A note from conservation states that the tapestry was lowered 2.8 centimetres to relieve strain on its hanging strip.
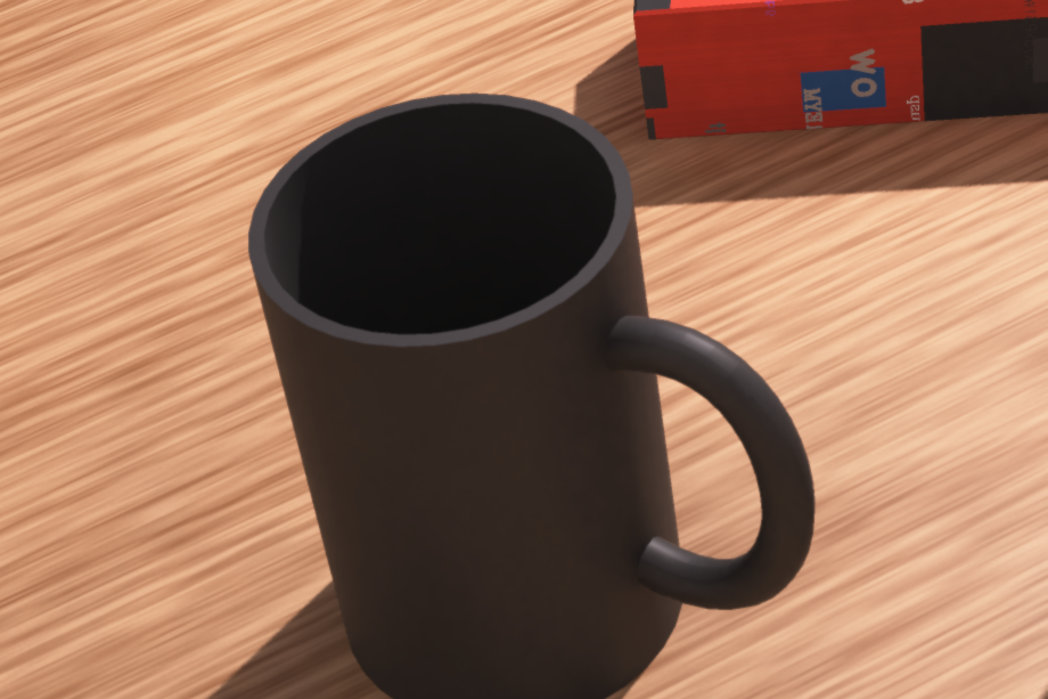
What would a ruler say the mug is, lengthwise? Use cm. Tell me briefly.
12.2 centimetres or so.

